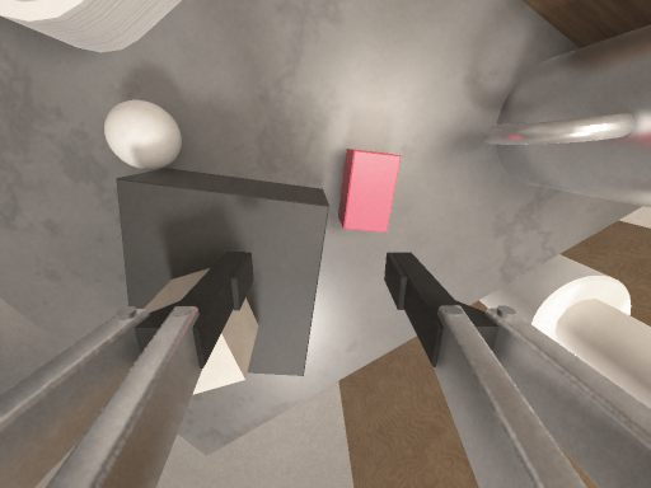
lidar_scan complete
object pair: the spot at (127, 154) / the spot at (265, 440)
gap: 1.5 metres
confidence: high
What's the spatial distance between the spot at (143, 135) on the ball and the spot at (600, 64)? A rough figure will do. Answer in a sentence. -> From the spot at (143, 135) on the ball to the spot at (600, 64) it is 0.24 metres.
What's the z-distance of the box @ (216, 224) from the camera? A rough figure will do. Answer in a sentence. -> The z-distance from the camera to the box @ (216, 224) is 0.15 metres.
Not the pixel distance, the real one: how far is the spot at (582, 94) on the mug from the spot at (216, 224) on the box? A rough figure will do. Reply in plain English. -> Straight-line distance, the spot at (582, 94) on the mug to the spot at (216, 224) on the box: 0.2 metres.
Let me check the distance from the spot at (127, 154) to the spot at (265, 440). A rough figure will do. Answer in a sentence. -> Between the spot at (127, 154) and the spot at (265, 440), the distance is 1.5 metres.
